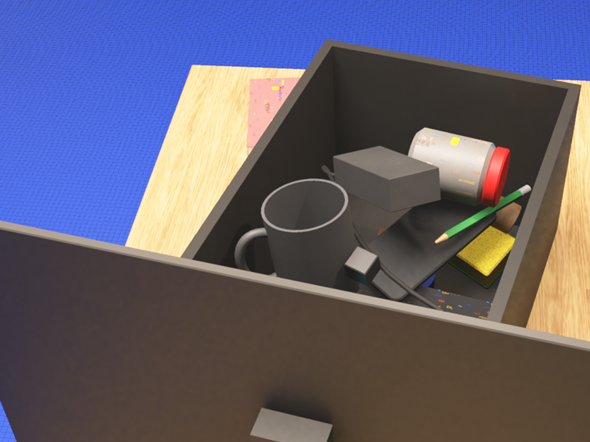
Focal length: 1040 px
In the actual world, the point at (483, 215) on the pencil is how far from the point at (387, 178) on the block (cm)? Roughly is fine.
about 16 centimetres

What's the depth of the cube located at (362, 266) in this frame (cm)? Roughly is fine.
about 101 centimetres

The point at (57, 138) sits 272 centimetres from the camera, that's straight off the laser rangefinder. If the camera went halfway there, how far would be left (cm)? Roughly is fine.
136 centimetres

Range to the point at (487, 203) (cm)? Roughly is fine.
about 106 centimetres

